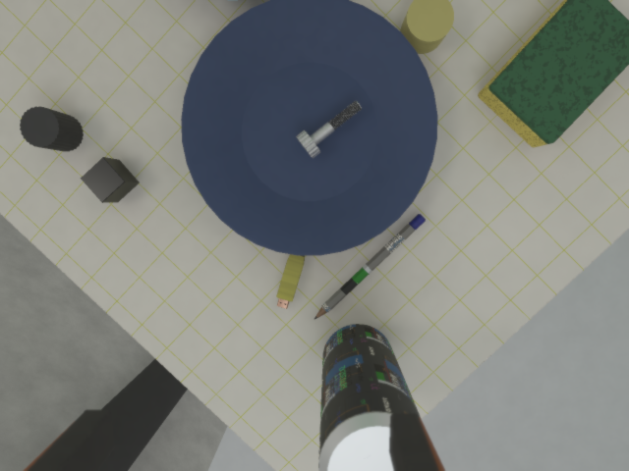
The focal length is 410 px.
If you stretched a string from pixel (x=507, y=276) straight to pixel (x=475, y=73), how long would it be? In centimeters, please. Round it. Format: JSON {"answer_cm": 15}
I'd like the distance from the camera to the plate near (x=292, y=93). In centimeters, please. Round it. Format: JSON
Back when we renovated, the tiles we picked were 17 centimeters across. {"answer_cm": 29}
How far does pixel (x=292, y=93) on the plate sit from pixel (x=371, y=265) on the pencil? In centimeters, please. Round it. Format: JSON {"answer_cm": 14}
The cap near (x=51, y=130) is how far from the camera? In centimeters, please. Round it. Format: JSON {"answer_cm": 28}
